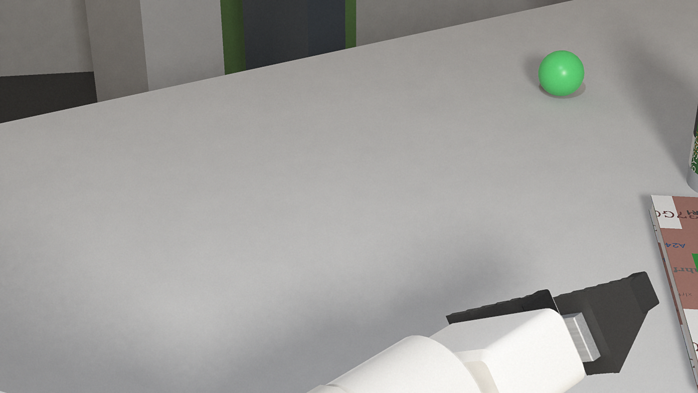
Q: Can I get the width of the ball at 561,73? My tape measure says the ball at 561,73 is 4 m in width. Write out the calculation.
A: 4 m can't be right, so I'll go by the picture.
Depth ≈ 100.1 cm
Opposite edges: (538, 73), (584, 73)
Size in the image = 584 - 538 = 46 px
Focal length ≈ 1080 px
Physical size = depth × size in the image / focal length = 100.1 × 46 / 1080 = 4.3 cm
